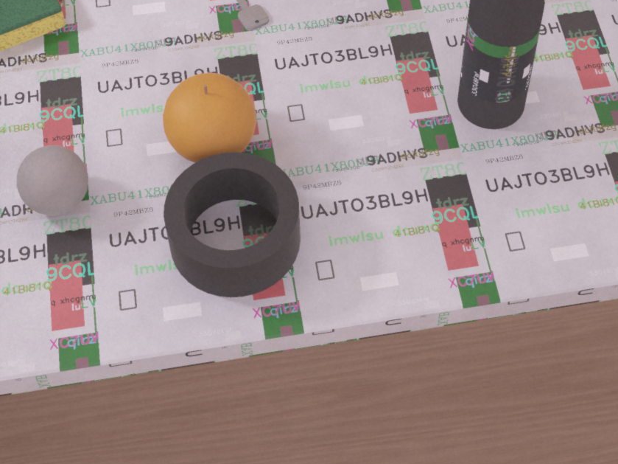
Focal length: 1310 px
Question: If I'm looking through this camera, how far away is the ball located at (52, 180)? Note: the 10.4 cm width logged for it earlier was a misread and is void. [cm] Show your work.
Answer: Real size ~ 5.6 cm
Edges: (16, 180), (88, 180)
Size in the image = 88 - 16 = 72 px
Distance from the camera = focal length * real size / size in the image = 1310 * 5.6 / 72 = 101.9 cm
